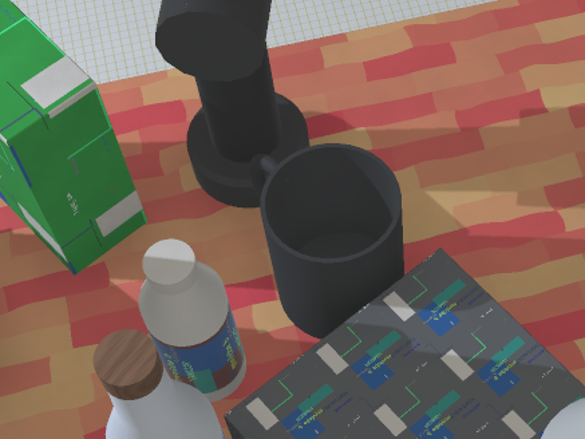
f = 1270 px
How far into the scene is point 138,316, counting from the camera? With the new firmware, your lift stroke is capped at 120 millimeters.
891 millimeters
